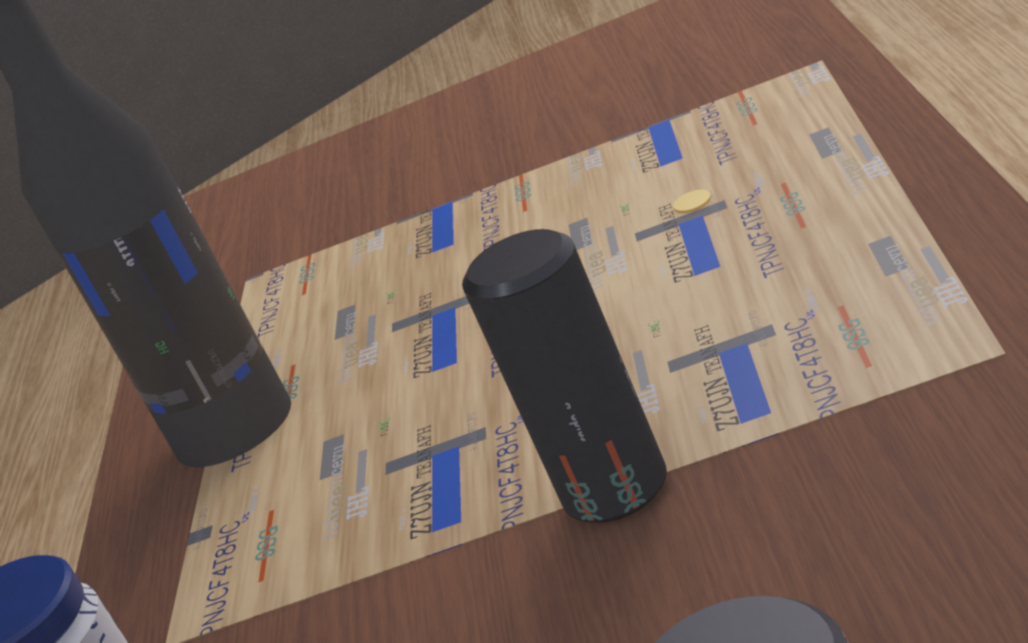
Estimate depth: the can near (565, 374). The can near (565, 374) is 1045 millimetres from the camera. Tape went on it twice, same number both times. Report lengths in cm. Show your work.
Distance = 104.5 cm (as stated)
So the depth is 104.5 cm.
